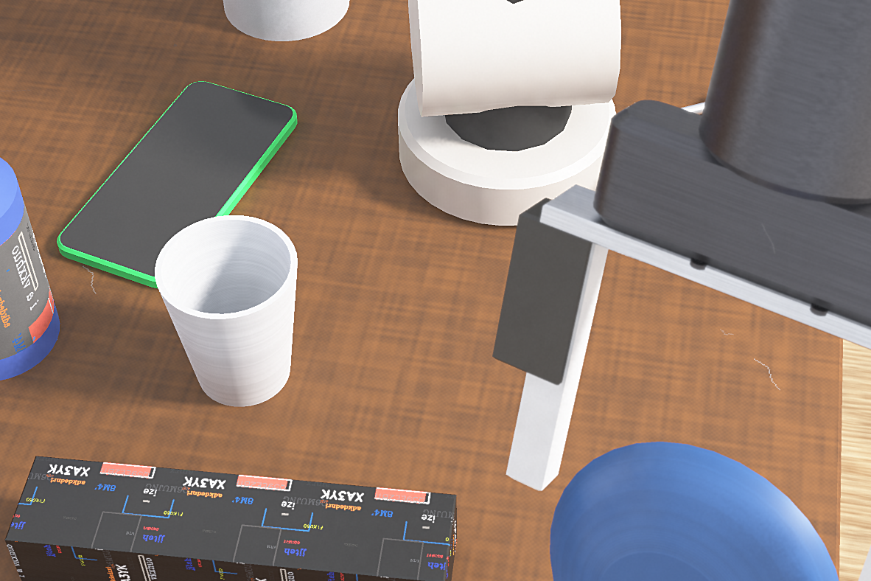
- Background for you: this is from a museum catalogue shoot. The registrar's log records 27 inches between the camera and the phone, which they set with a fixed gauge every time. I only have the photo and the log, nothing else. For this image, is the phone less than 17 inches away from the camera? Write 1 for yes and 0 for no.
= 0
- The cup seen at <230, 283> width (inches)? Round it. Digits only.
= 2
